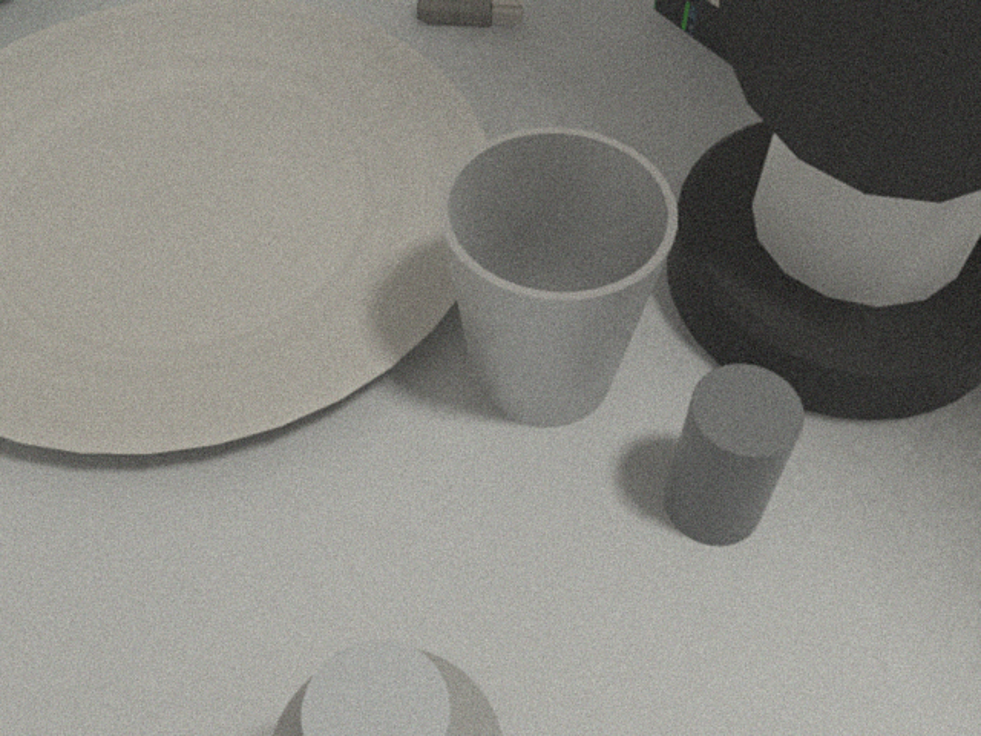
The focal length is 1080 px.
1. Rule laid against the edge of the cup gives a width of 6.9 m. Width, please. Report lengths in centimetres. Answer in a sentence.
6.9 m can't be right. It looks like about 6.9 centimeters.
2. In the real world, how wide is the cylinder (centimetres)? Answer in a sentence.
It's about 3.3 centimeters across.
